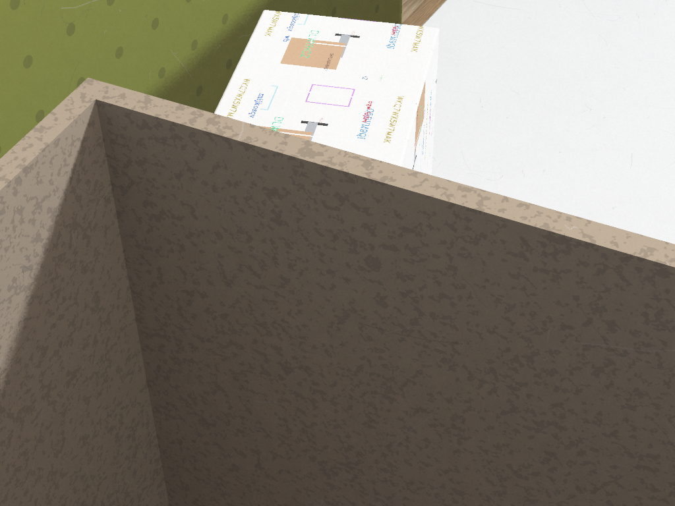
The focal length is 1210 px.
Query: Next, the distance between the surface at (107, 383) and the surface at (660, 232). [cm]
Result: My estimate is 33.7 cm.
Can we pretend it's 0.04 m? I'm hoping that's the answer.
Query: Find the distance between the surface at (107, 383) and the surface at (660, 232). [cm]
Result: Just about 33.7 cm.
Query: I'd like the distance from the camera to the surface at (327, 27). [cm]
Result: Looks like 41.8 cm.
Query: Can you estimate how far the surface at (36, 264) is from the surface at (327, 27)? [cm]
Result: Estimated: 14.2 cm.
